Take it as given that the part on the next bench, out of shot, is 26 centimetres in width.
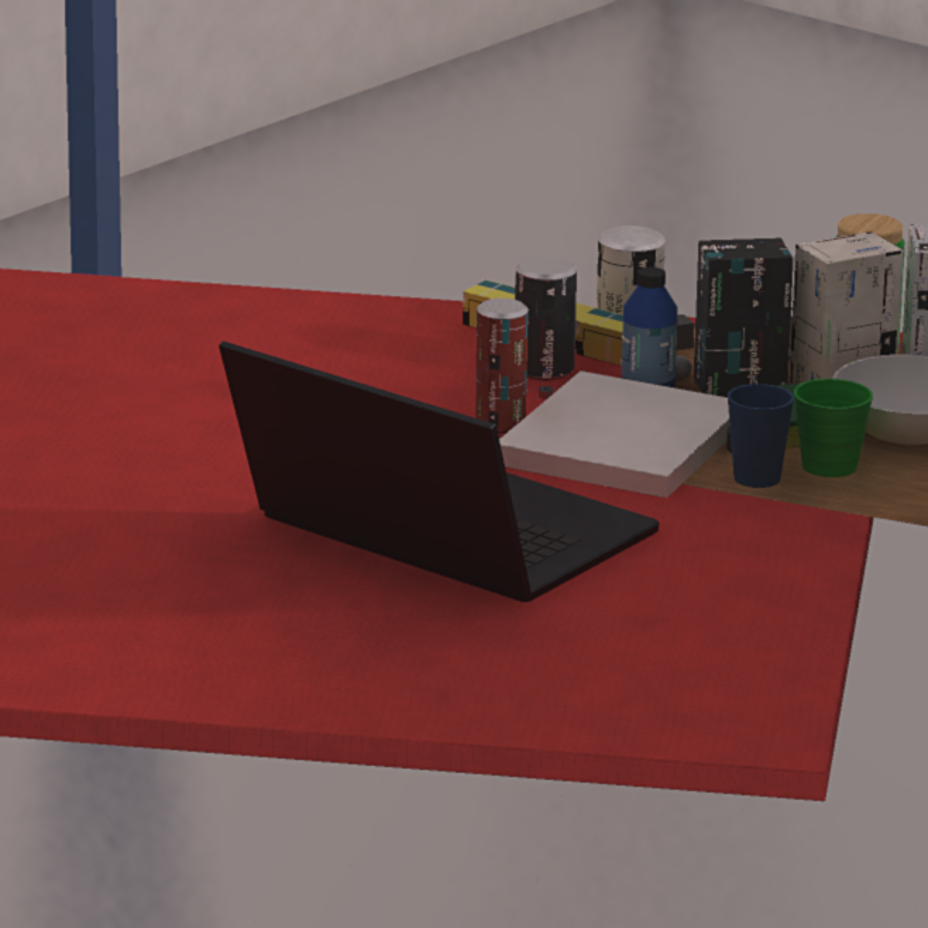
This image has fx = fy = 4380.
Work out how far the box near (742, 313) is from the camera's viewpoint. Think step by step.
Real span ≈ 10.1 cm
Endpoints: (695, 315), (790, 319)
Apparent span = √((790 − 695)² + (319 − 315)²) = 95 px
Depth = focal length × real span ÷ apparent span = 4380 × 10.1 ÷ 95 = 465.7 cm
